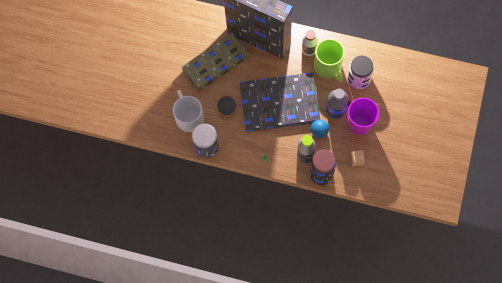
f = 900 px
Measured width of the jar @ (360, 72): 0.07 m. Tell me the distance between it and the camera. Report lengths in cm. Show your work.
Real size ≈ 7.0 cm (as stated)
Endpoints: (348, 69), (372, 74)
Size in the image = sqrt((372 - 348)^2 + (74 - 69)^2) = 25 px
Distance = focal length * real size / size in the image = 900 * 7.0 / 25 = 252.0 cm
